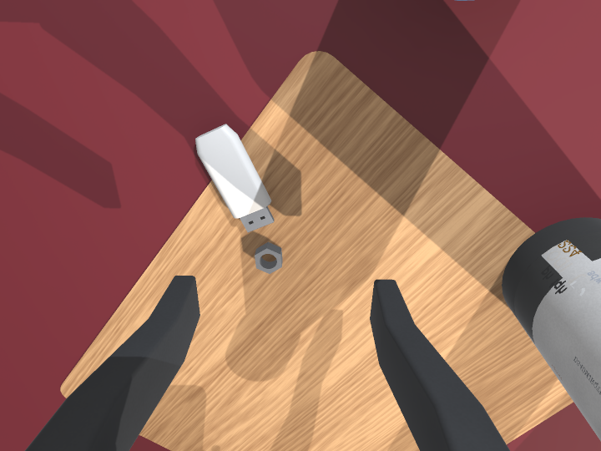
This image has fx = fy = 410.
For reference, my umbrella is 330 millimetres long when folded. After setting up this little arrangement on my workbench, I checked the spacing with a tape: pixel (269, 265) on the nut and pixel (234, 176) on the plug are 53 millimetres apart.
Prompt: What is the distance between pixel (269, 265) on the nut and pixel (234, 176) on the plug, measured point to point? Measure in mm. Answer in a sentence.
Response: It's 53 millimetres, as stated.

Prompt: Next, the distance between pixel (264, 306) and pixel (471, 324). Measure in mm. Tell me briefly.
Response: Straight line: 119 millimetres.

